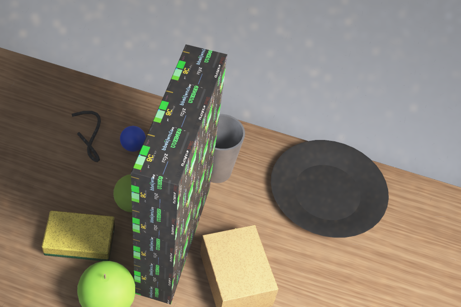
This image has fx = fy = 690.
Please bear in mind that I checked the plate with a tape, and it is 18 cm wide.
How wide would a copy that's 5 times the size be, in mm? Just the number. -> 900
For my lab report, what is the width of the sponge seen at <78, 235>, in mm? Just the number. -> 66
